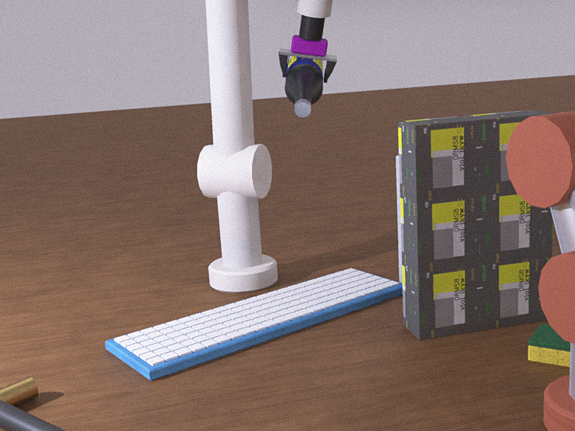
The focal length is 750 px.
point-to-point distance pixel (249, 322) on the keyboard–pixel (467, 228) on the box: 0.315 m.
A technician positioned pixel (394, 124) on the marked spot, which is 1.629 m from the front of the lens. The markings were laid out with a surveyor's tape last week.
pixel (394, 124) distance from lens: 1.629 m.
